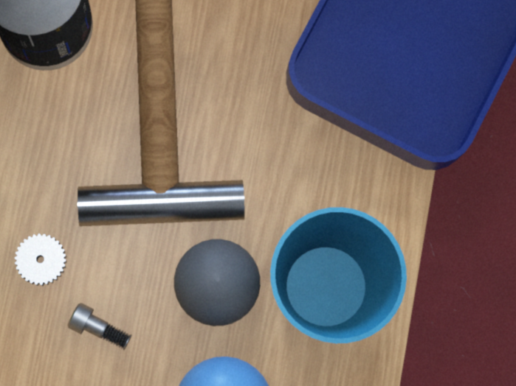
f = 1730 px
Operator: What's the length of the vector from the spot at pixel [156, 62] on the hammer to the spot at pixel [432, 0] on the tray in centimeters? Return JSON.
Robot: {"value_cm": 19.7}
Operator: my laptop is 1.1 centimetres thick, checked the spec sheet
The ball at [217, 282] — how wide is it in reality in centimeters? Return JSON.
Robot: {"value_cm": 5.5}
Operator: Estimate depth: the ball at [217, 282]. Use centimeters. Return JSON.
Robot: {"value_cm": 109.8}
